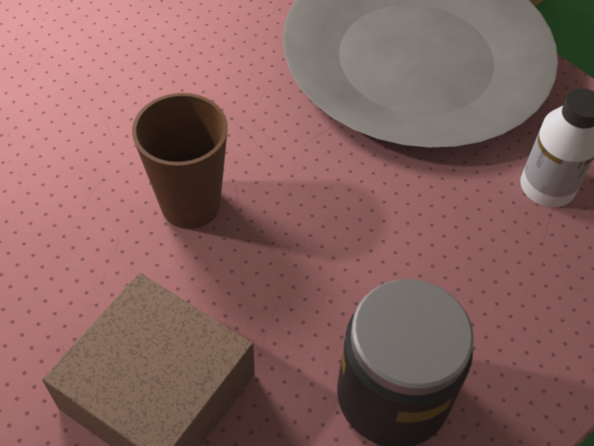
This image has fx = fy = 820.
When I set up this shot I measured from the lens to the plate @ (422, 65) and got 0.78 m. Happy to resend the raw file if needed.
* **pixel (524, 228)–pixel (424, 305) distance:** 0.2 m
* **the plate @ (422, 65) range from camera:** 0.78 m
